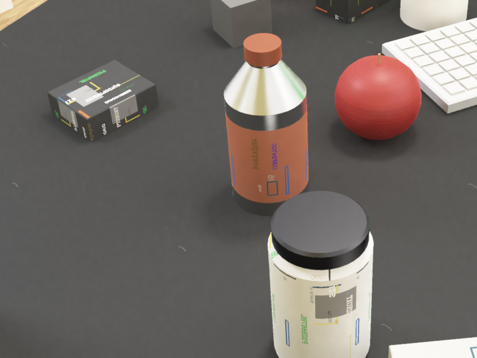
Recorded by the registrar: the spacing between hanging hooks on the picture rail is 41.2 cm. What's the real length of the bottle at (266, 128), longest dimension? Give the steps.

Distance from the camera: about 74.9 cm
Endpoints: (262, 33), (270, 216)
Span in the image = sqrt((270 - 262)^2 + (216 - 33)^2) = 183 px
Focal length: about 910 px
True span = distance from the camera * span in the image / focal length = 74.9 * 183 / 910 = 15.1 cm
